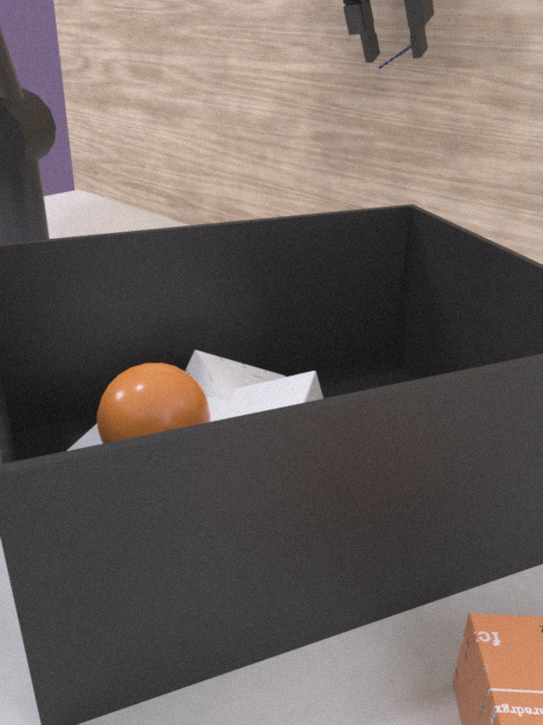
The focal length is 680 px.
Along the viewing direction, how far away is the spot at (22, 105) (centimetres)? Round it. about 80 centimetres
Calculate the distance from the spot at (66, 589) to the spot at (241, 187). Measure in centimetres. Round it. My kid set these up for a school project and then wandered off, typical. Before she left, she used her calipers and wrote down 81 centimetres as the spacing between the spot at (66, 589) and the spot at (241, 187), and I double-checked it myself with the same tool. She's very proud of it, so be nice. 81 centimetres
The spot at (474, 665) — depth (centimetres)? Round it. about 35 centimetres
